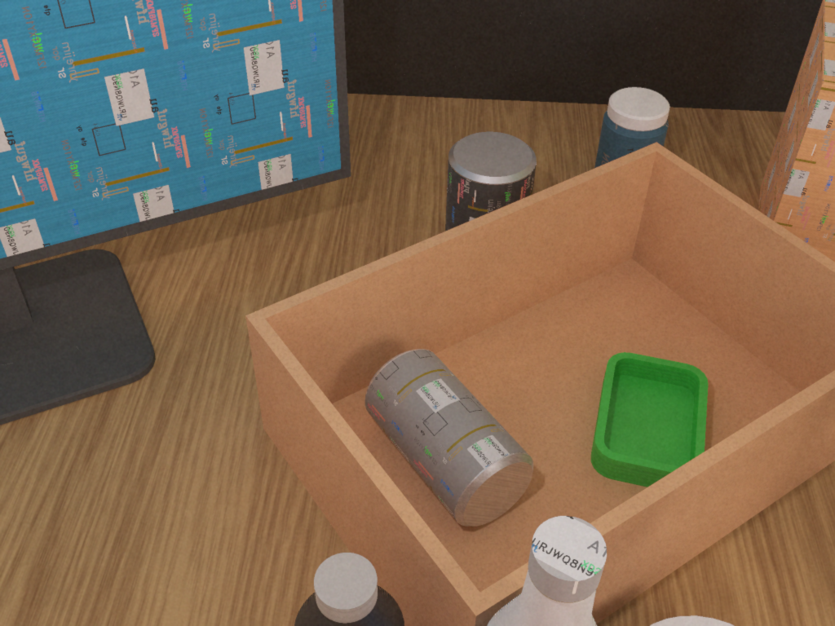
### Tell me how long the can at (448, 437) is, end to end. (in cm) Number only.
13.3

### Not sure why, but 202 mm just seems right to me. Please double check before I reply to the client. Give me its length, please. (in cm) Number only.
13.3

